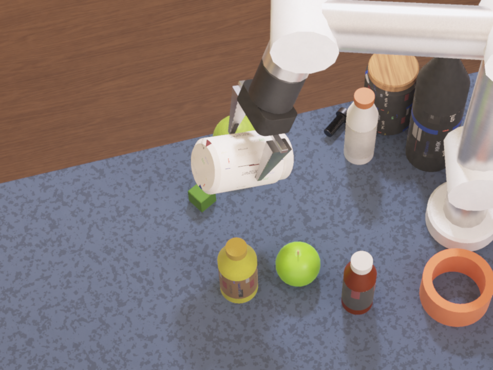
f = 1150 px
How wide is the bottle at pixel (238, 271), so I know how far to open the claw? I'd put it at 0.05 m.
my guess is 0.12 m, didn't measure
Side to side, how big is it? My estimate is 0.05 m.
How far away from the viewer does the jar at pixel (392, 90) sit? Its depth is about 1.72 m.
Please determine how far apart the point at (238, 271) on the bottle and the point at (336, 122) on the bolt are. ~0.34 m
